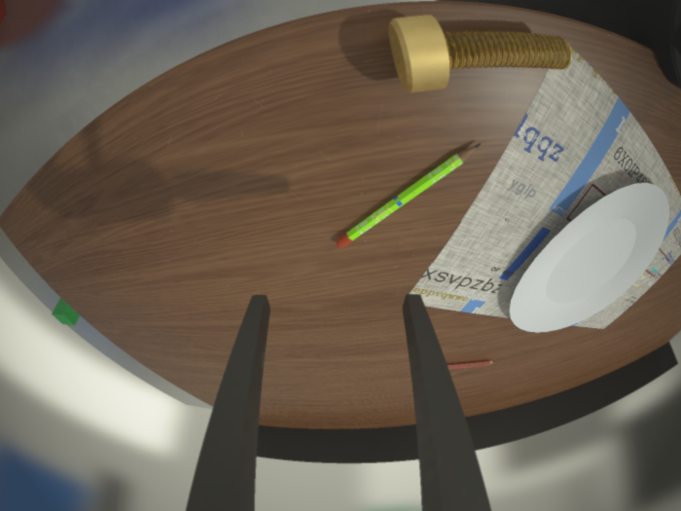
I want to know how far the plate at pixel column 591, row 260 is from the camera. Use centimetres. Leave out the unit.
21.8

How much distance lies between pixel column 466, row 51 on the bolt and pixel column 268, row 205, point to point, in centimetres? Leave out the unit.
15.8

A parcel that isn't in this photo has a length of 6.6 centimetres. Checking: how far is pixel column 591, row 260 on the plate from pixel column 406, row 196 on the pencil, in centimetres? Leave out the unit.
24.1

